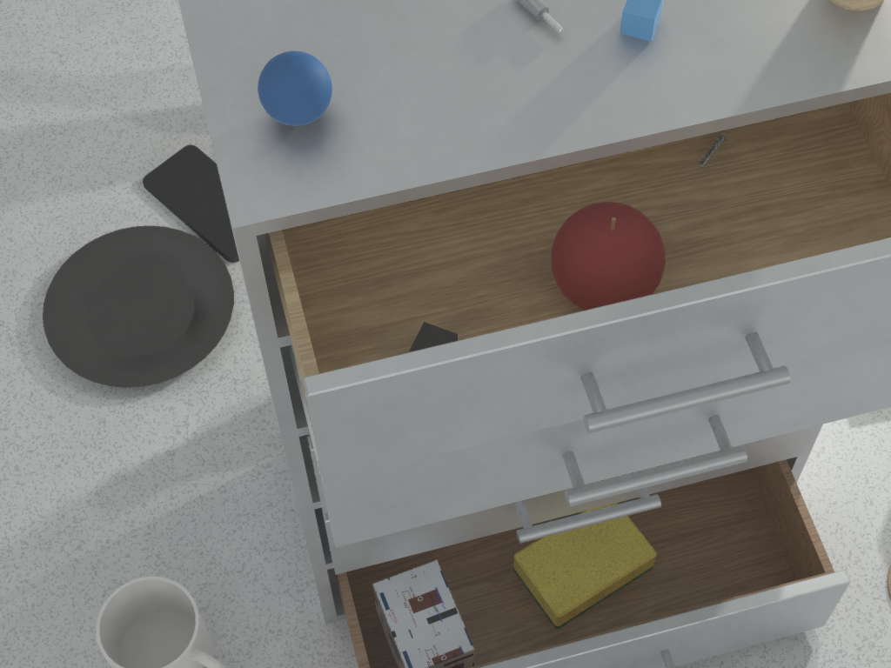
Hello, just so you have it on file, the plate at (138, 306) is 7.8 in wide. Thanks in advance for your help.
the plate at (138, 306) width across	7.8 in
